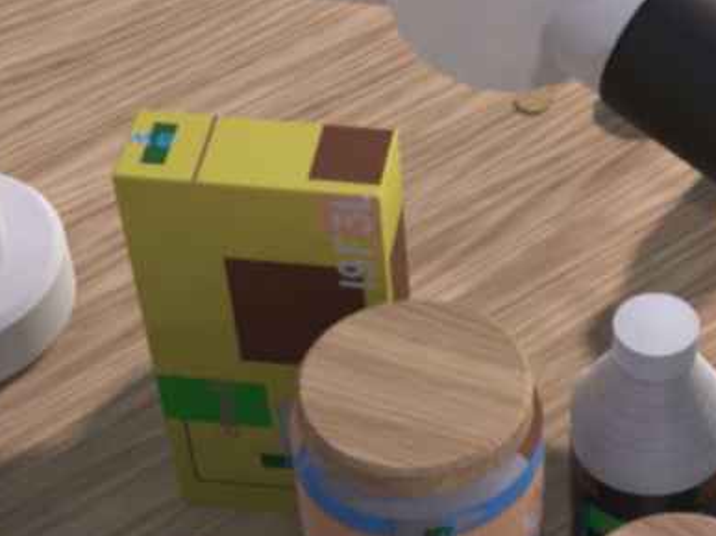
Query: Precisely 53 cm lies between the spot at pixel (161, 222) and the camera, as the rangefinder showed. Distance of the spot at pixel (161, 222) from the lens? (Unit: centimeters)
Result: 53 cm.
